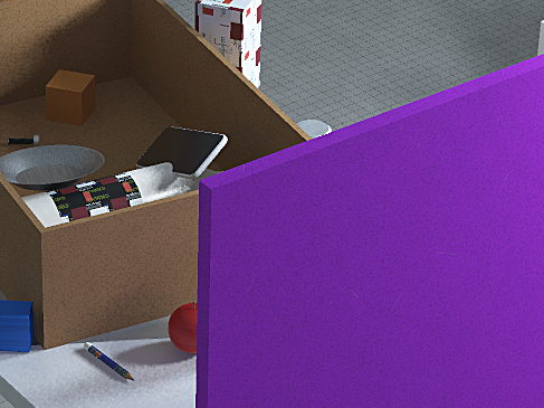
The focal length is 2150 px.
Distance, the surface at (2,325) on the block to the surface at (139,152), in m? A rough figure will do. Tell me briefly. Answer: Straight line: 0.5 m.
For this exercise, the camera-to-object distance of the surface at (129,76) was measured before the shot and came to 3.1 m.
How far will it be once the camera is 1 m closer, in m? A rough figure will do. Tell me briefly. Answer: That would be 2.1 m.
